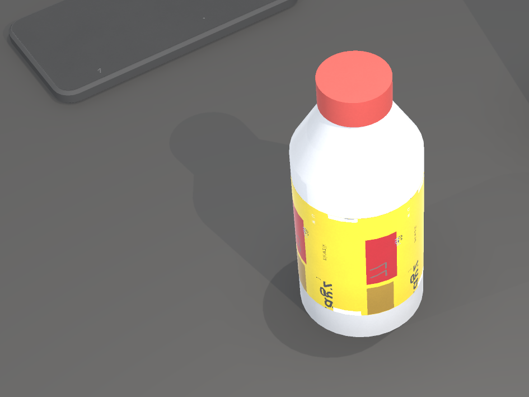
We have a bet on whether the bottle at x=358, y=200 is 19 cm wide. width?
~5.3 cm
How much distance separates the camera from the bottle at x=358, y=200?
~63.7 cm
